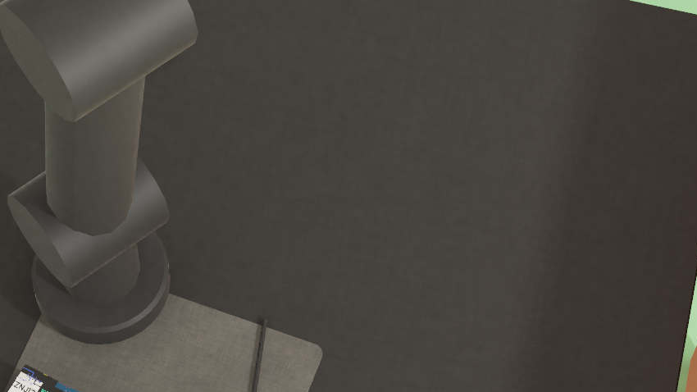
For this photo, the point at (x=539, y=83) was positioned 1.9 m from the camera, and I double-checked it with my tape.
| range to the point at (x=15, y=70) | 1.9 m. |
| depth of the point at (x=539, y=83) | 1.9 m. |
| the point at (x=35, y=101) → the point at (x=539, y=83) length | 0.5 m. |
